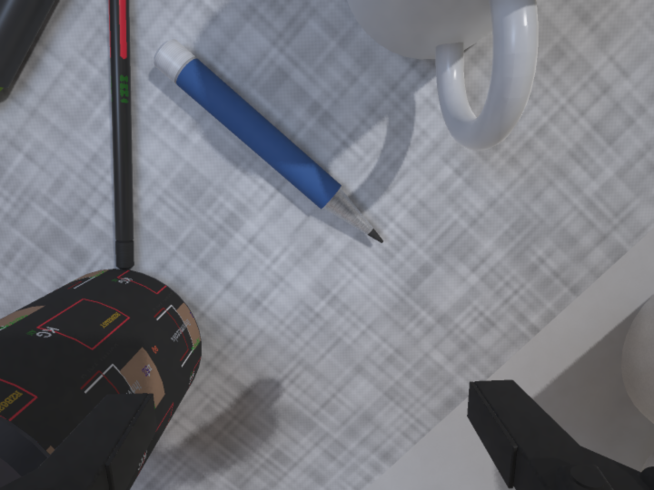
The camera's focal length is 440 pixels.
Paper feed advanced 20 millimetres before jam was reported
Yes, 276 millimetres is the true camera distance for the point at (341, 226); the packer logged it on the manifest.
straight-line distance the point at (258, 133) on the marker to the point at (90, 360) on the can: 141 millimetres
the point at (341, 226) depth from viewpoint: 276 millimetres
